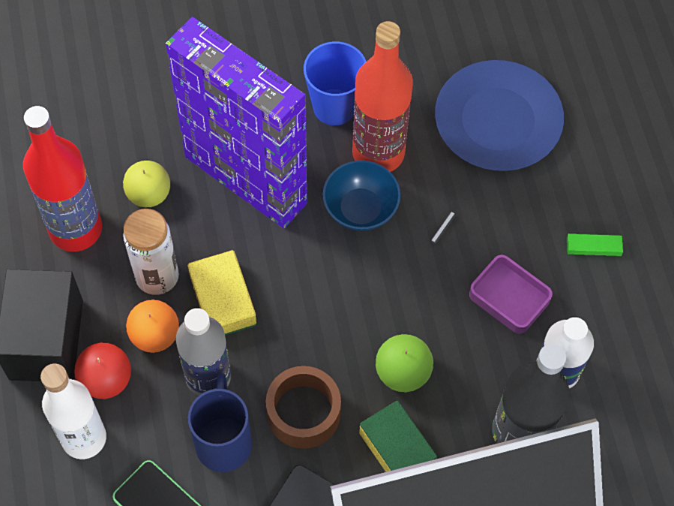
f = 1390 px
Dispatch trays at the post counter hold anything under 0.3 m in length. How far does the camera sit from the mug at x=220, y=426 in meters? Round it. Roughly 1.8 m
